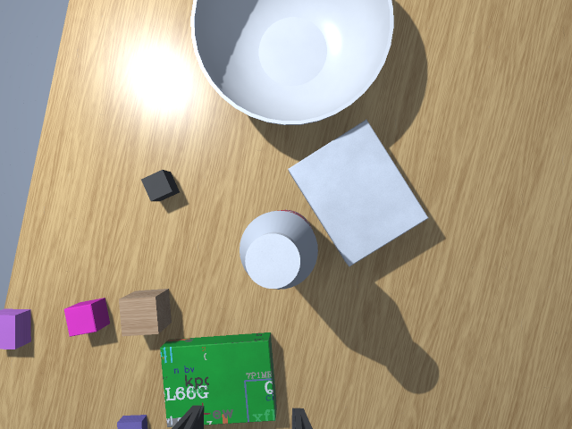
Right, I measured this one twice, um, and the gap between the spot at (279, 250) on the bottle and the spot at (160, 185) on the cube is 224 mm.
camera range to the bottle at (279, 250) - 231 mm
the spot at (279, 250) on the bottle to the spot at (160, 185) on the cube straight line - 224 mm
